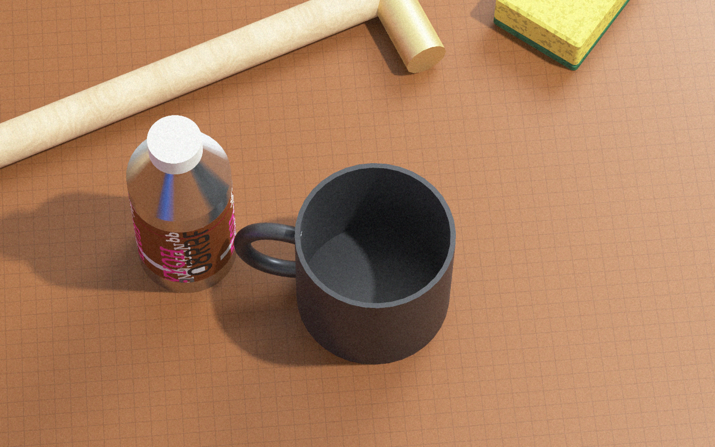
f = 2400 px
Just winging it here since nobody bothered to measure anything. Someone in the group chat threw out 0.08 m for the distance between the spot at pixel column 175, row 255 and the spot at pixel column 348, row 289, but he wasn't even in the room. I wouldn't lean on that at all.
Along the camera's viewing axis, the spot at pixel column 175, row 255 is 1.38 m out.
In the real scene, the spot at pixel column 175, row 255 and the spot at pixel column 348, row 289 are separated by 0.11 m, point to point.
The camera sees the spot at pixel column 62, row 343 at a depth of 1.41 m.
